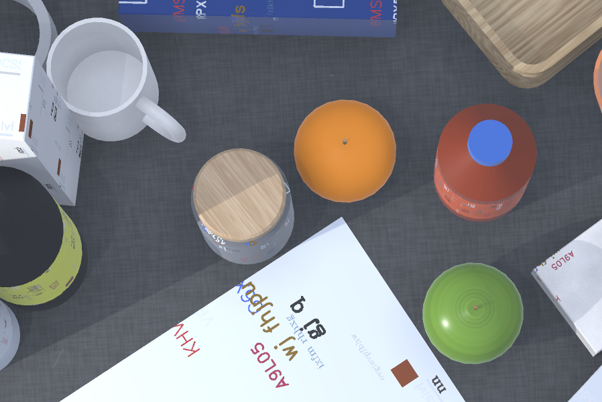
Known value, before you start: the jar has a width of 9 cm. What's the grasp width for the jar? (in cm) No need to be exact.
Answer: 9 cm
